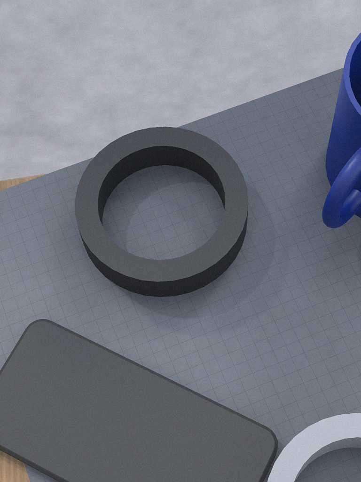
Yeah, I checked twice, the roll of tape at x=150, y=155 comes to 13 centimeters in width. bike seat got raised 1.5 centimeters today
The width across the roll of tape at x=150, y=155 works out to 13 centimeters.
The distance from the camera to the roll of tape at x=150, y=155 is 74 centimeters.
